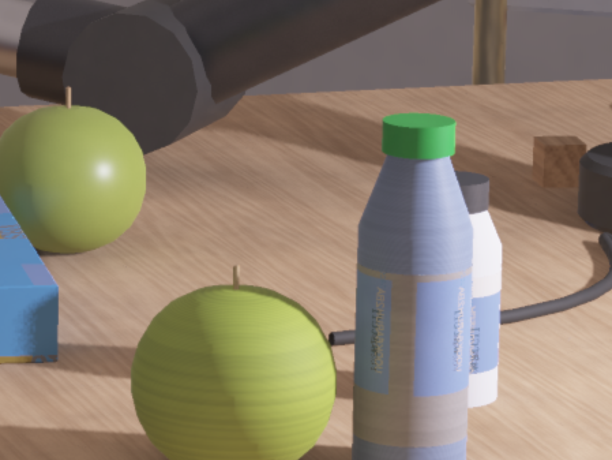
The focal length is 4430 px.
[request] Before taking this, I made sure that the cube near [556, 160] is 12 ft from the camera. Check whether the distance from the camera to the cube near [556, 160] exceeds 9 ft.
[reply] Yes.
